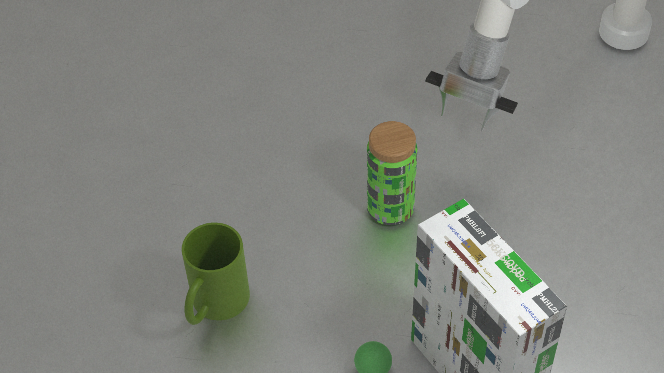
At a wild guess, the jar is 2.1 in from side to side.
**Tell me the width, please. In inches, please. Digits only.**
2.3

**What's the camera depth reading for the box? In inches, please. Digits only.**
44.5

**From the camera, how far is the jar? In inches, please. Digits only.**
53.8

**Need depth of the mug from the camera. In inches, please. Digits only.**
51.8

